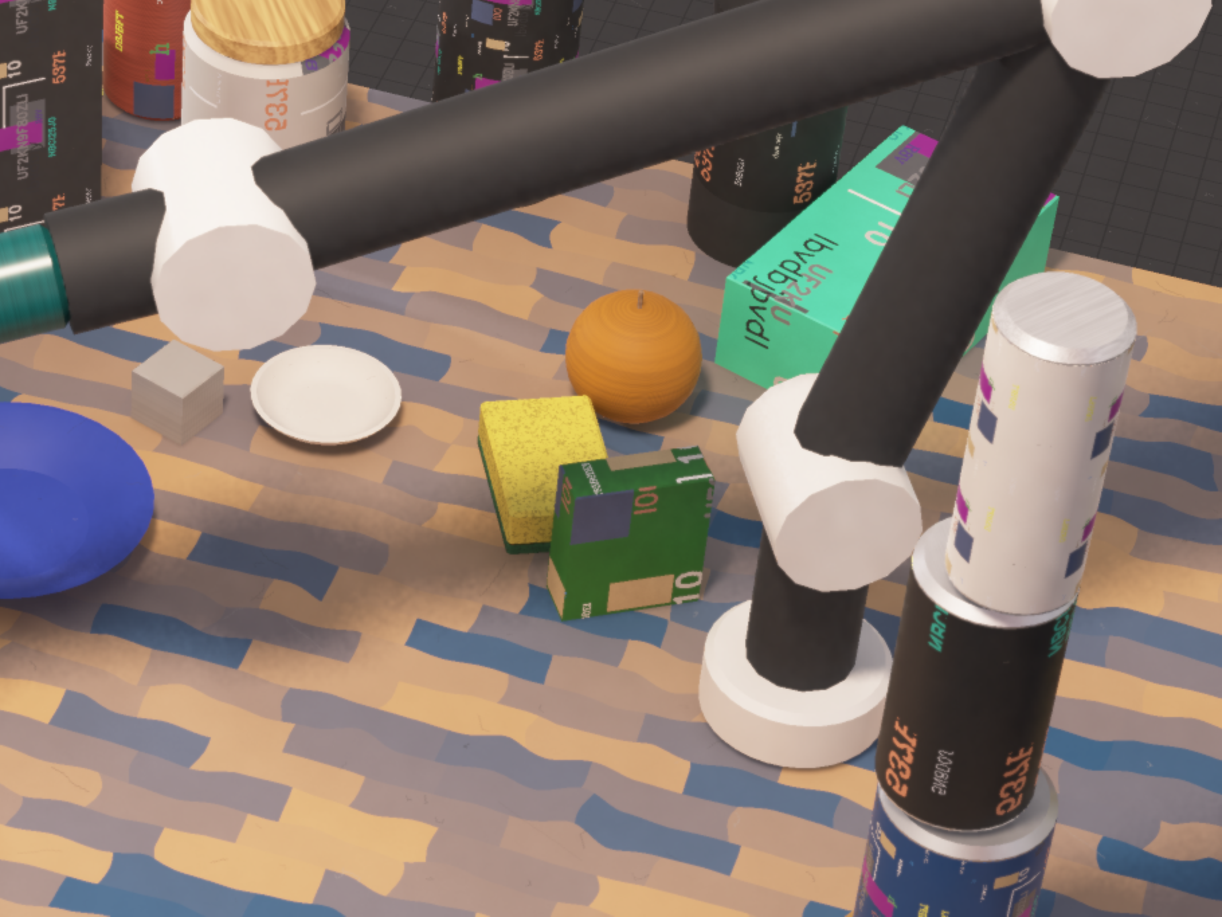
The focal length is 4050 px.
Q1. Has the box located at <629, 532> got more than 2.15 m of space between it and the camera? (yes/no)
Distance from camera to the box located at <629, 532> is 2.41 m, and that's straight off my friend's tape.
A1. Yes

